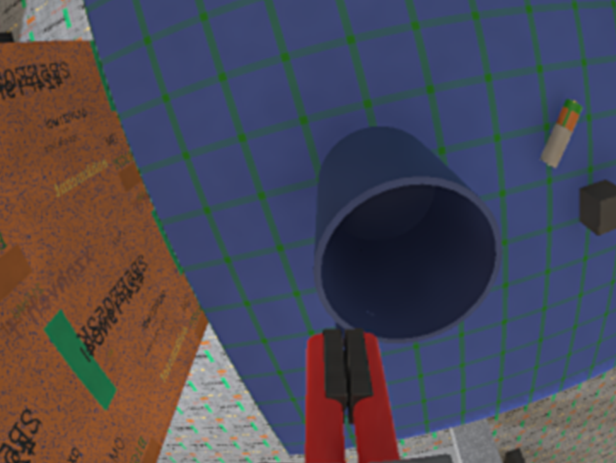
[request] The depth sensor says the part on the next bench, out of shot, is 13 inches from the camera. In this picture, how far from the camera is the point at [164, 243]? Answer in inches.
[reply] 25.2 inches.
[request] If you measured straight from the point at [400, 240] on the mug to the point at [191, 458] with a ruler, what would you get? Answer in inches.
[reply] 100 inches.
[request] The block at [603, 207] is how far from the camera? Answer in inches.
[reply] 8.6 inches.
